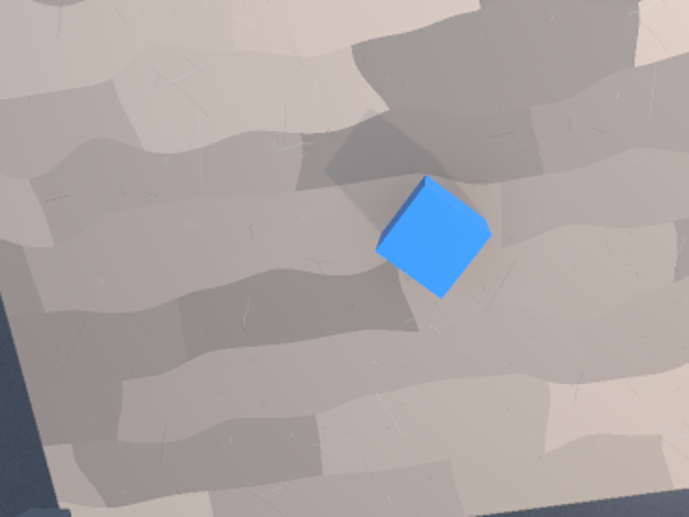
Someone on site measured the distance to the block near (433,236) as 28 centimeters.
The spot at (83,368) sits 35 centimeters from the camera.
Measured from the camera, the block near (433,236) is 28 centimeters away.
